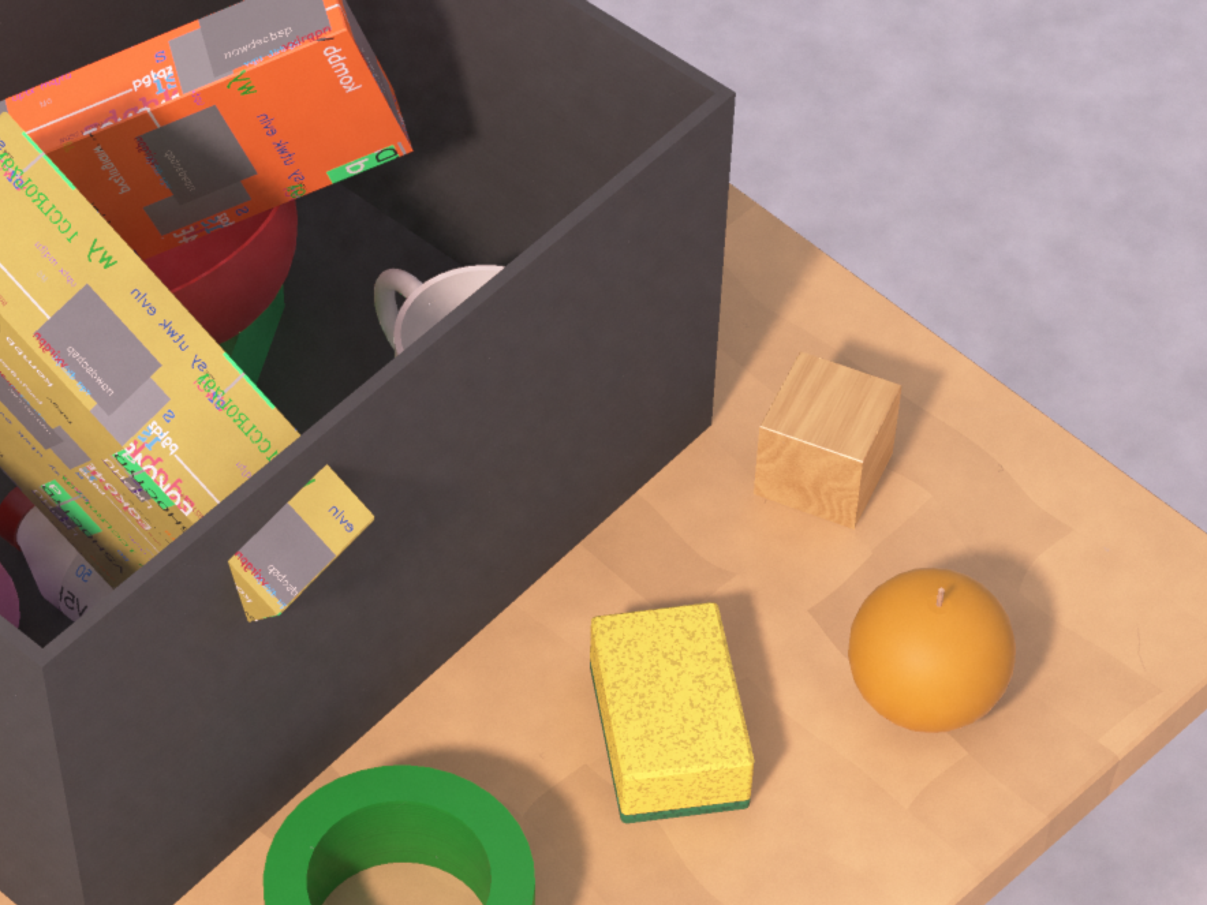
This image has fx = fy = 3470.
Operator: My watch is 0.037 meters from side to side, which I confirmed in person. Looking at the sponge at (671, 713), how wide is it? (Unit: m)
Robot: 0.06 meters
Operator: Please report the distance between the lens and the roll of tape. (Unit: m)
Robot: 1.46 meters
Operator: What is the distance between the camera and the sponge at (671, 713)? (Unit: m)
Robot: 1.48 meters
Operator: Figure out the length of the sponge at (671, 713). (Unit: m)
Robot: 0.09 meters
